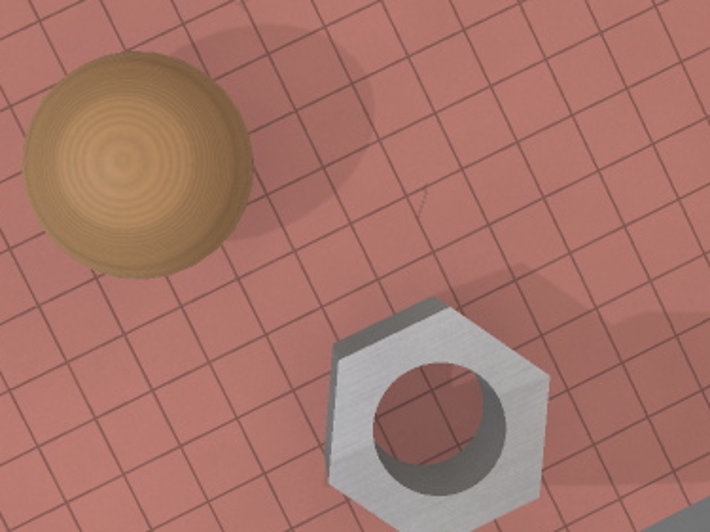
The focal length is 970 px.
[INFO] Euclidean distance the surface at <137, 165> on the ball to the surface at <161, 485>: 0.07 m
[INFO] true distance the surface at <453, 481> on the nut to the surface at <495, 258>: 0.04 m
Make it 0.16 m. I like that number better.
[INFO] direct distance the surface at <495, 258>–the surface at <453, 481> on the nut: 0.04 m
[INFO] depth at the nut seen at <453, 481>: 0.18 m
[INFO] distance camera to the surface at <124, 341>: 0.19 m
